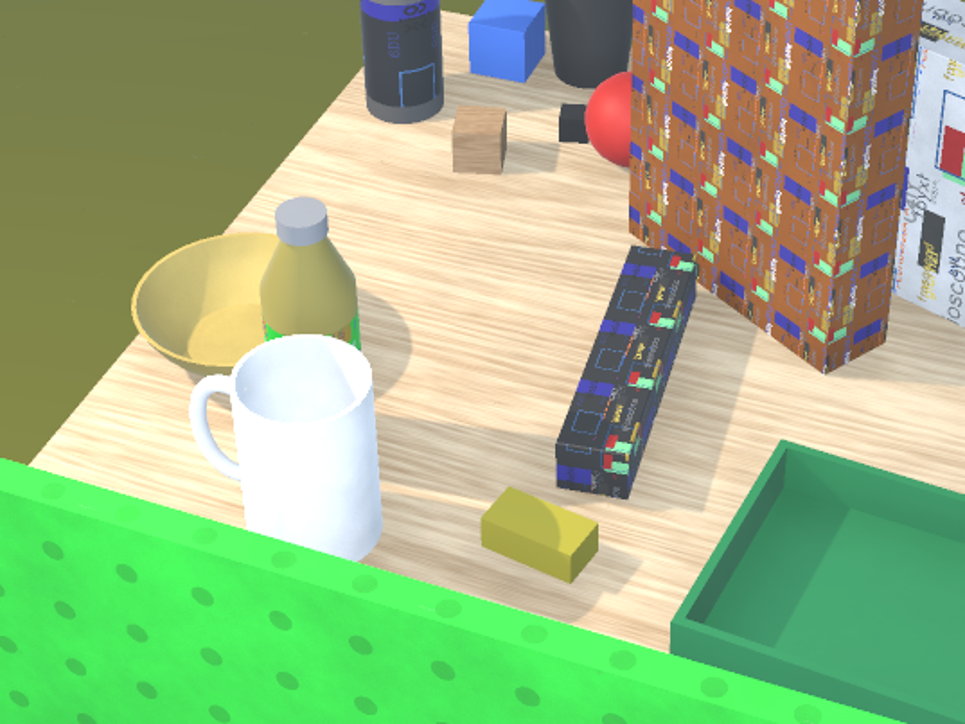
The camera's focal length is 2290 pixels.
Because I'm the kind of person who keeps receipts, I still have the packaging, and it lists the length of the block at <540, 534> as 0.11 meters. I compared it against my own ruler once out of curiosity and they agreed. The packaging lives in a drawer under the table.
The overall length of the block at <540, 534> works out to 0.11 meters.
